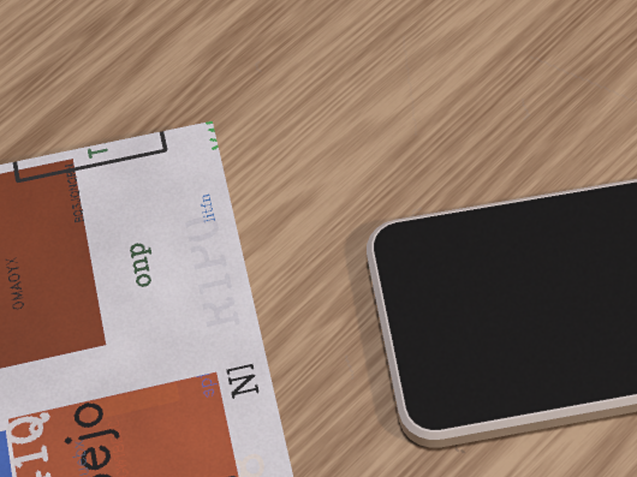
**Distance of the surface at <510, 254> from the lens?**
The depth is 0.494 metres.

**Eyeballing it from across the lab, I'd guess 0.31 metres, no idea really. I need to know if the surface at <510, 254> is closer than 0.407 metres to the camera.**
no

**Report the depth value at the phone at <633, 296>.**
Looks like 0.484 metres.

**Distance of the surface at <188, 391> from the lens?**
The depth is 0.472 metres.

